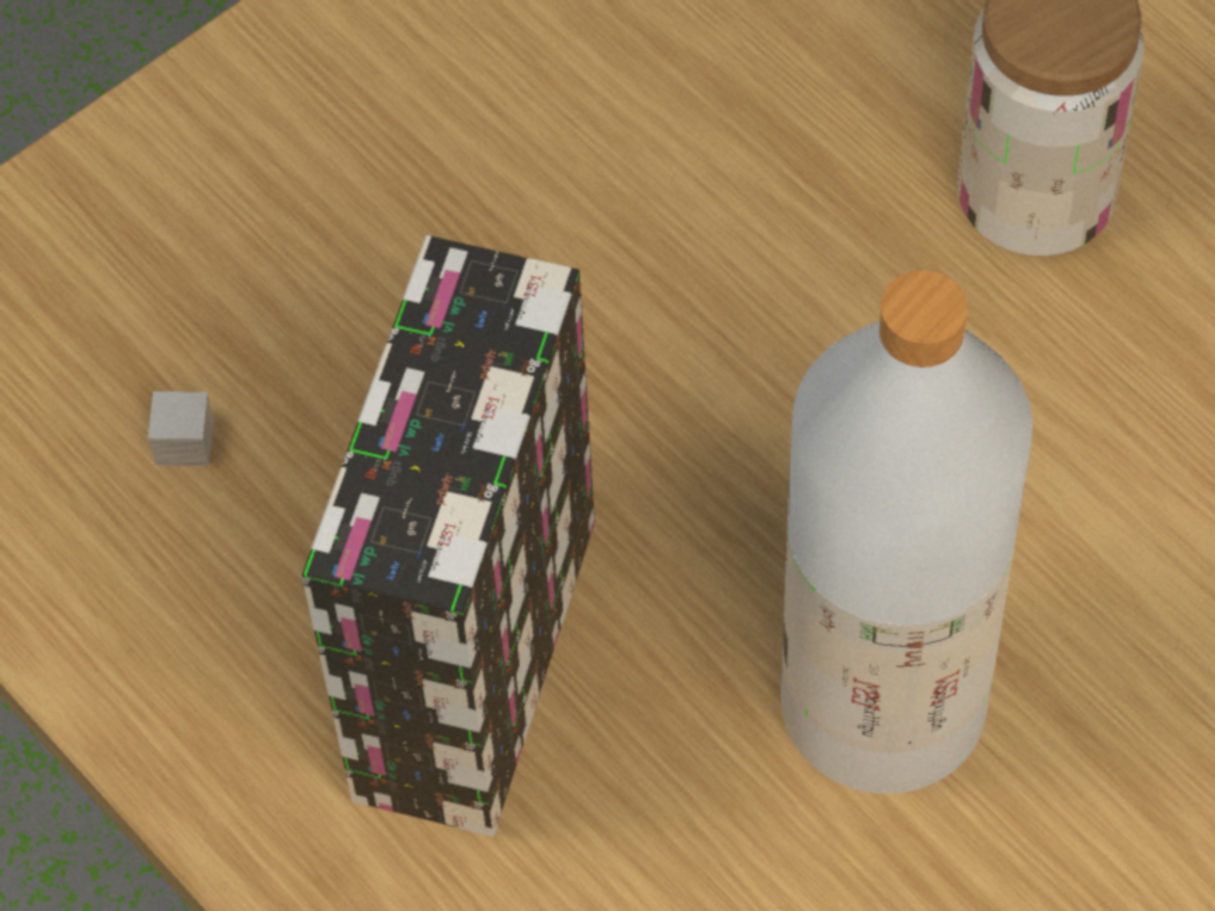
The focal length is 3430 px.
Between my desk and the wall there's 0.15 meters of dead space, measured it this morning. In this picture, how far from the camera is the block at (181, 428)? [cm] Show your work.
Real size ≈ 2.7 cm
Opposite edges: (149, 428), (212, 428)
Size in the image = 212 - 149 = 63 px
Depth = focal length × real size / size in the image = 3430 × 2.7 / 63 = 147.0 cm
